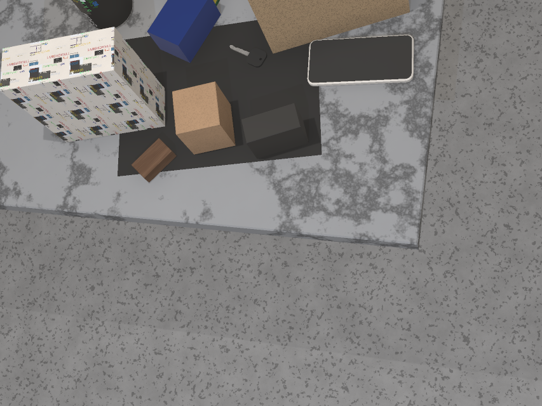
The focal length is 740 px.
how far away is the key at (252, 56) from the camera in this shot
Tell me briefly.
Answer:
106.9 centimeters or so.
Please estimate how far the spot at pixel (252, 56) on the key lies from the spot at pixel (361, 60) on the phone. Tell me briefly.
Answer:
Looks like 15.9 centimeters.
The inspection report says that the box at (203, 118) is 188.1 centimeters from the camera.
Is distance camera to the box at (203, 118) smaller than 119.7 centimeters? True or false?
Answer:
False
